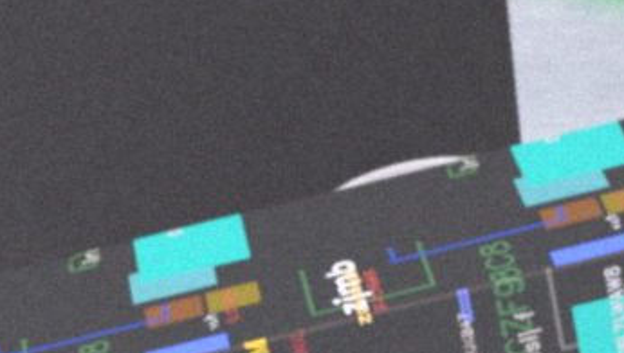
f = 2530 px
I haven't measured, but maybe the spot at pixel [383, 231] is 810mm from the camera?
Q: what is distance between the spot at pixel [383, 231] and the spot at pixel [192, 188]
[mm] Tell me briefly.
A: roughly 233mm
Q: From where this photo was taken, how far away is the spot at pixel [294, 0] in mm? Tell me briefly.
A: Somewhere near 810mm.
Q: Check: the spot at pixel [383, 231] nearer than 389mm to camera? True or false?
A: False.
